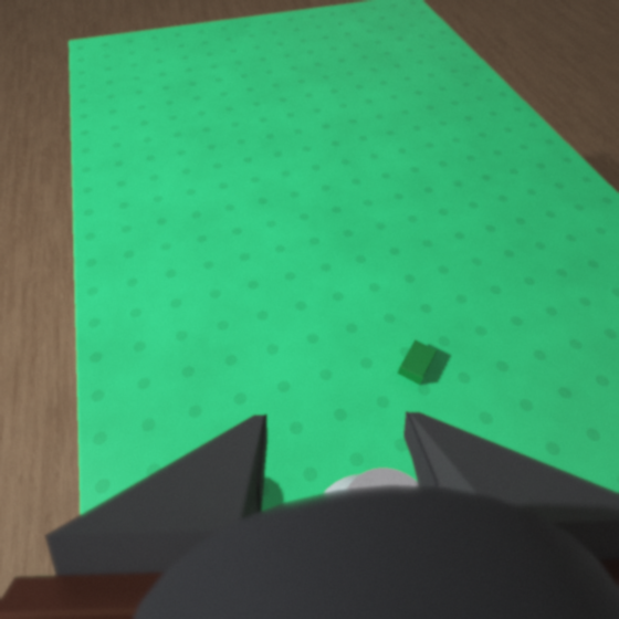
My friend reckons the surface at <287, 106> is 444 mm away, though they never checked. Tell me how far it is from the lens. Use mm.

522

